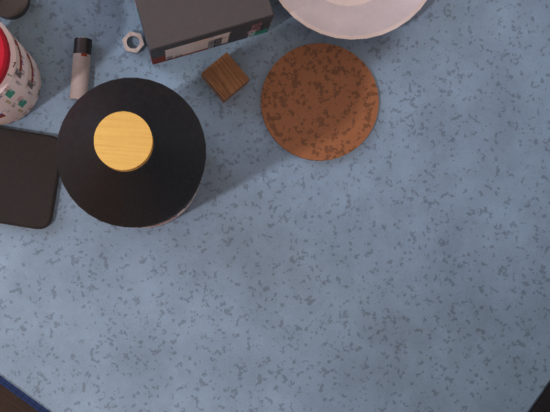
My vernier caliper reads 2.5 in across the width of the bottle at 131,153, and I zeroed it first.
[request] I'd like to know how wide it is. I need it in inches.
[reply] 2.5 in
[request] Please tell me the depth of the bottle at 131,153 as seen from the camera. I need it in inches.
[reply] 15 in
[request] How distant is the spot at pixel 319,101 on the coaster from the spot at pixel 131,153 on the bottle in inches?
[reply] 9.9 in
